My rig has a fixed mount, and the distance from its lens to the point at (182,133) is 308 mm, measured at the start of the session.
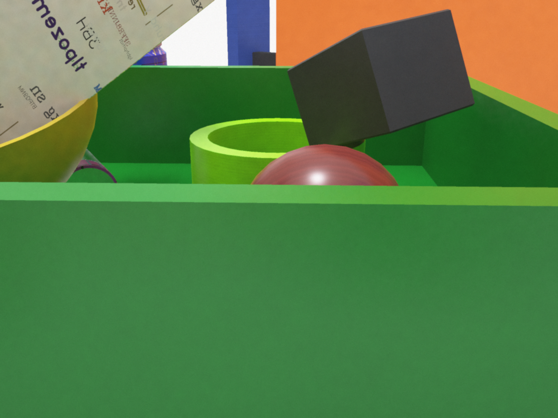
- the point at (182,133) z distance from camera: 308 mm
